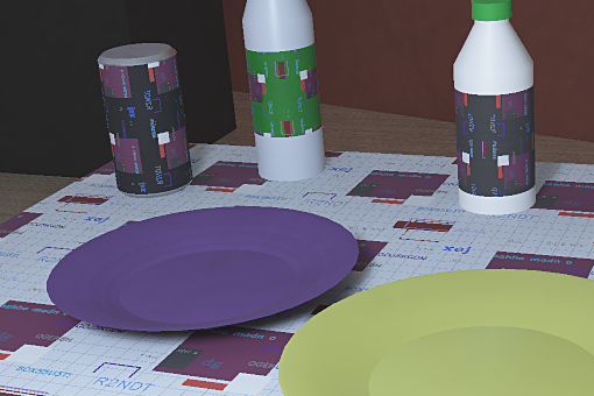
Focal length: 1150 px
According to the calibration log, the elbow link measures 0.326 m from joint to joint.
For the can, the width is 0.064 m.
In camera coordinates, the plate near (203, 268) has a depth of 0.827 m.
